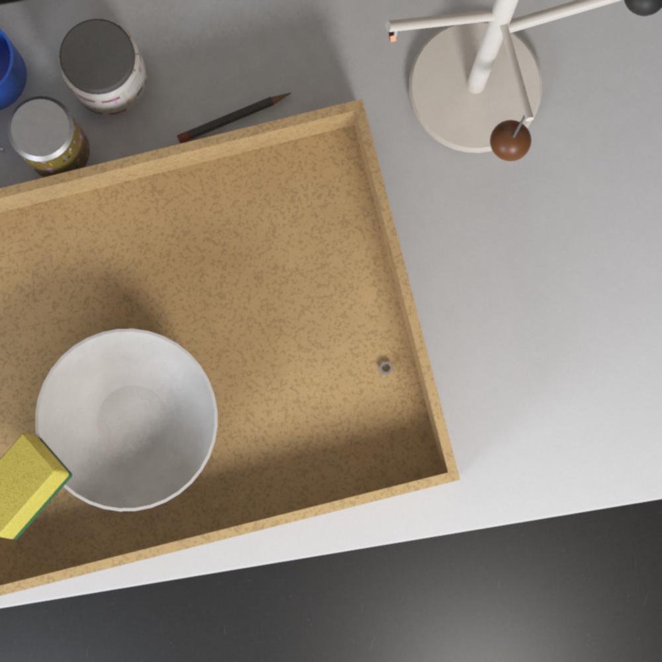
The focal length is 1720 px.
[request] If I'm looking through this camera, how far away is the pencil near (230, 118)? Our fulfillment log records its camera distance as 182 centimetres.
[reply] 182 centimetres
